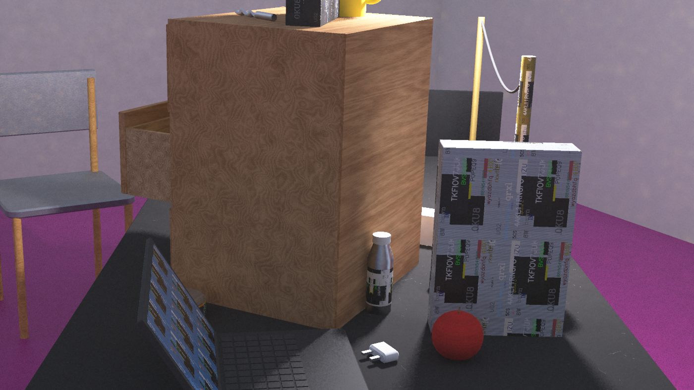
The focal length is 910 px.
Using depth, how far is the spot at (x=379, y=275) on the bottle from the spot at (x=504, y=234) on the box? Roughly 0.22 m.
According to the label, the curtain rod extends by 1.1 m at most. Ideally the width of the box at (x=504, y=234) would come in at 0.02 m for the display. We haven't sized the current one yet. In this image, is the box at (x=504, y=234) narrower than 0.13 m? No.
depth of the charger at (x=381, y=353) Roughly 1.34 m.
